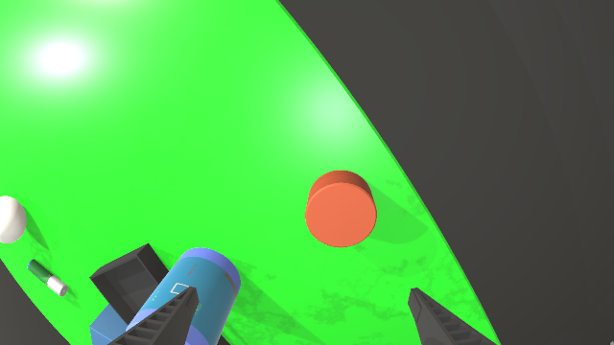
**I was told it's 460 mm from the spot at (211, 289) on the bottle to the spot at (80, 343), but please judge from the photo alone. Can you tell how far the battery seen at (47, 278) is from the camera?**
274 mm

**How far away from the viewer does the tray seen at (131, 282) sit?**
267 mm

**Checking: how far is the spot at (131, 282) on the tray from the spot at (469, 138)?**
1186 mm

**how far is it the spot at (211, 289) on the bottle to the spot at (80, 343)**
359 mm

